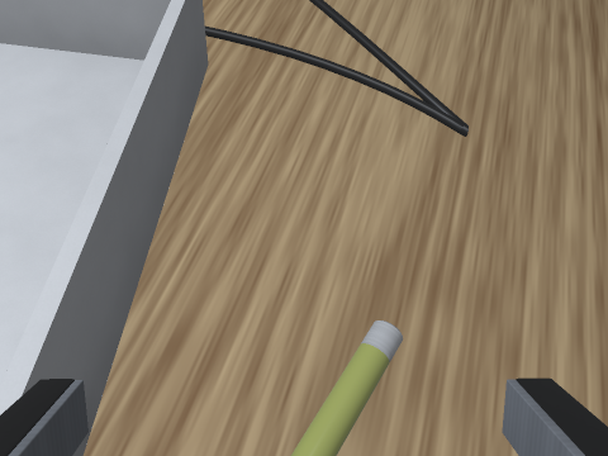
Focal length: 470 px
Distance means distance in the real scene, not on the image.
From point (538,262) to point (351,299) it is 11 cm.
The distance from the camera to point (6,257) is 23 cm.
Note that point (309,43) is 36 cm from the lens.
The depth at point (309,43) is 36 cm.
